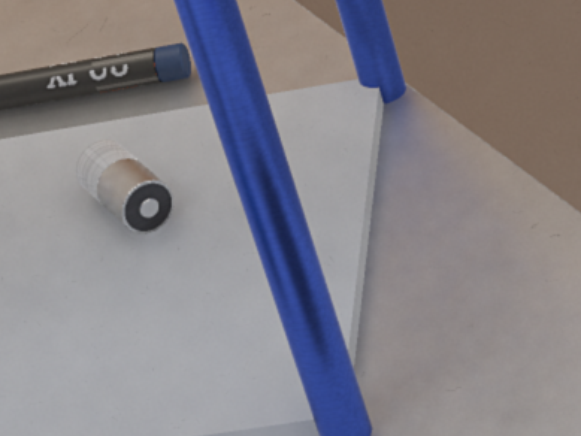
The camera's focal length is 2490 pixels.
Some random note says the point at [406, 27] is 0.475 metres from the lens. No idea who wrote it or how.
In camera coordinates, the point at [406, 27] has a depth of 2.62 metres.
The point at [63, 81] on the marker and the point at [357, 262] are 0.247 metres apart.
